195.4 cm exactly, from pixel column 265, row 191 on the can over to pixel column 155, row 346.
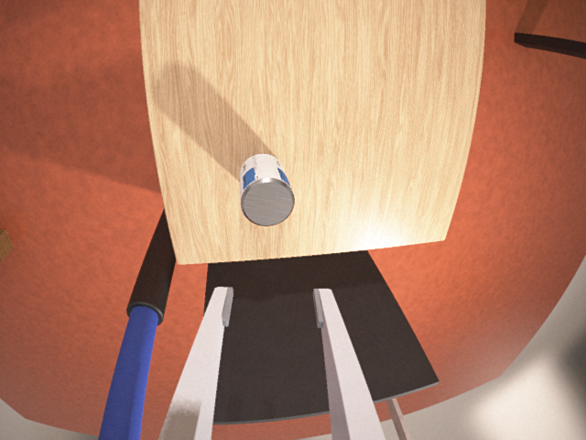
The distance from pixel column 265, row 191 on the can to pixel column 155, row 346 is 195.4 cm.
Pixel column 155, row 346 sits 179.7 cm from the camera.
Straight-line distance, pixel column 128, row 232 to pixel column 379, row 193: 127.4 cm.
